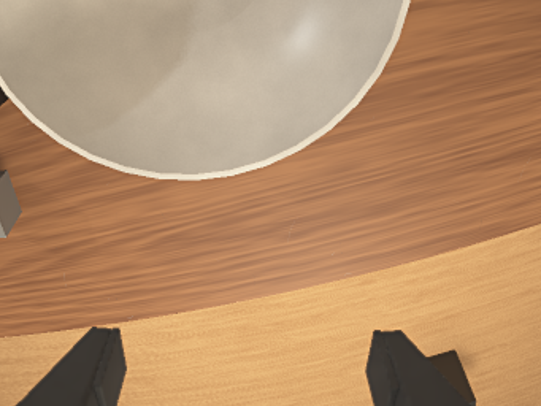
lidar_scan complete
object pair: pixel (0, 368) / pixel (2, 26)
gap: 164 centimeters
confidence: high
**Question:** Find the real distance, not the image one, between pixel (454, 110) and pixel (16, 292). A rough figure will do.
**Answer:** 32 centimeters

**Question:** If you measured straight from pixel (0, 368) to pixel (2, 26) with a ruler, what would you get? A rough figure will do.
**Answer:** 164 centimeters

